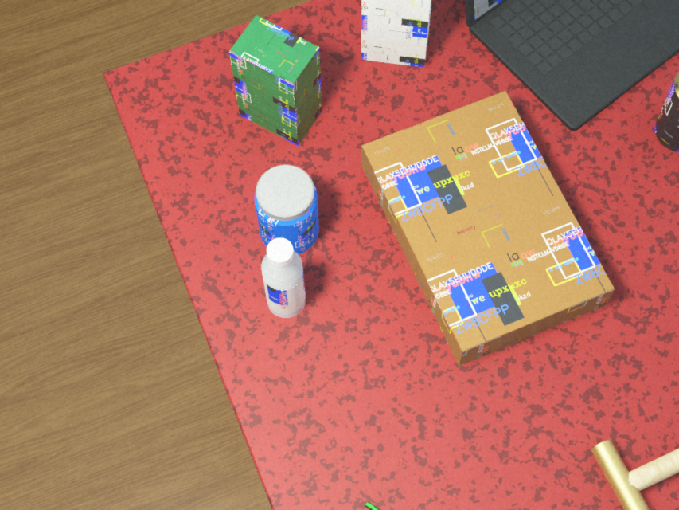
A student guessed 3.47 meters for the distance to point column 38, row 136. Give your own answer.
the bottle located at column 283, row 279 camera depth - 1.51 meters.
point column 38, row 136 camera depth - 2.77 meters.
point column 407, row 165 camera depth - 1.64 meters.
